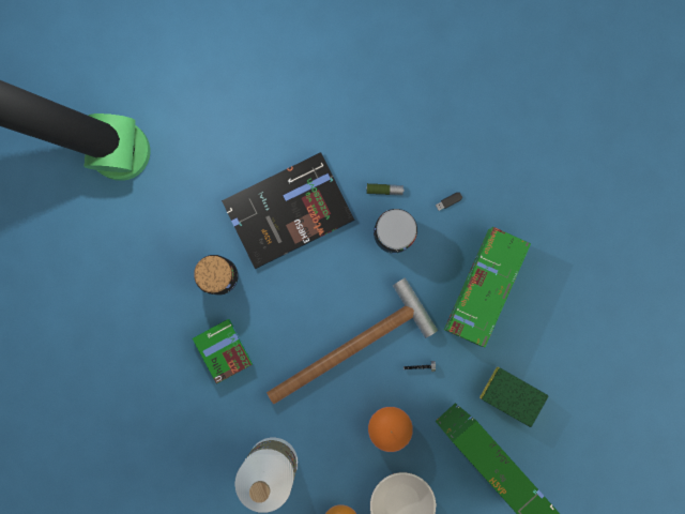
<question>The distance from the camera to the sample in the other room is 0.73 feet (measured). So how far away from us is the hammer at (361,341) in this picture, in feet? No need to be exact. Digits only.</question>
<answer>6</answer>
